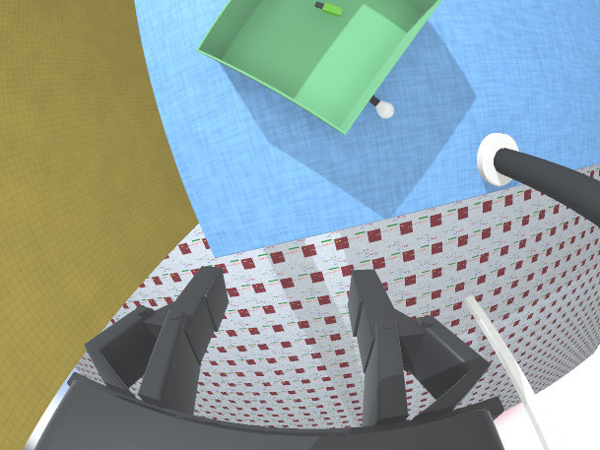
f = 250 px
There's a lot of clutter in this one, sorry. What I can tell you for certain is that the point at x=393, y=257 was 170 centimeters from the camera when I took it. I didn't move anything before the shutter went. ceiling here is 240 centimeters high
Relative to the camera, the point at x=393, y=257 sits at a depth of 170 centimeters.
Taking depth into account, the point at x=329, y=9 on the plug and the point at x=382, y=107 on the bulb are 21.6 centimeters apart.
